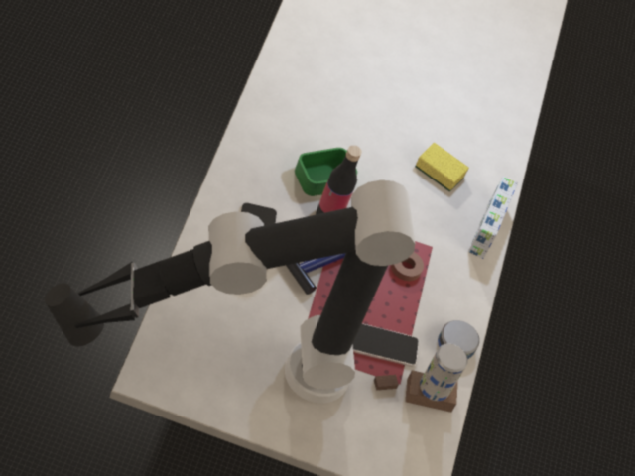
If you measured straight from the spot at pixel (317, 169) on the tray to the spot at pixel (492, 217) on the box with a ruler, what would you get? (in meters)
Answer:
0.41 meters
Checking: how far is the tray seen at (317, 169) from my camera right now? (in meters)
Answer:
3.31 meters
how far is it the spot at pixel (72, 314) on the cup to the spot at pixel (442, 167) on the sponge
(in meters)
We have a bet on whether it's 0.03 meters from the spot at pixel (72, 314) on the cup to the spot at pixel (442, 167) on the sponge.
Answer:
1.03 meters
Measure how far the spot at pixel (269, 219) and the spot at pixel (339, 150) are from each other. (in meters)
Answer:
0.25 meters
